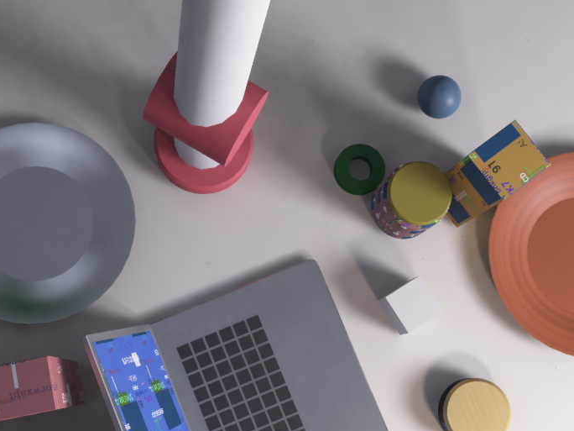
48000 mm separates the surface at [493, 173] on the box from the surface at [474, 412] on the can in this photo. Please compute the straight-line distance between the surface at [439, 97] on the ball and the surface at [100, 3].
466 mm
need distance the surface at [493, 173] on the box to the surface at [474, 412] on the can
48000 mm can't be right. It looks like about 314 mm.
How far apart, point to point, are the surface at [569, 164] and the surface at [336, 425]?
457 mm
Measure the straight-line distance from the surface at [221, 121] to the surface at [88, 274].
319 mm
